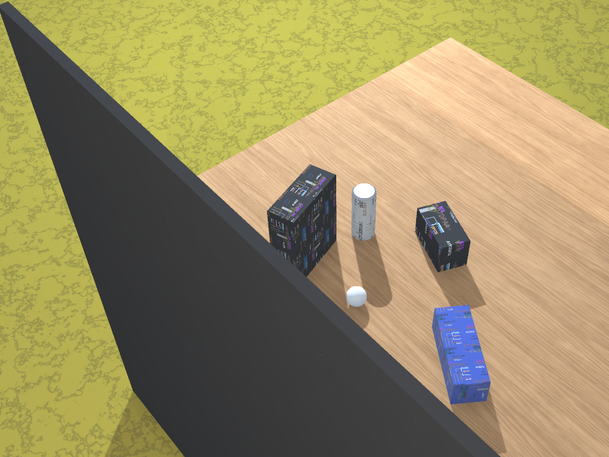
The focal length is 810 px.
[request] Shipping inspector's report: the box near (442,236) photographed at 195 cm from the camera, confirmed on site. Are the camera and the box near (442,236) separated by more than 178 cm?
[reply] Yes
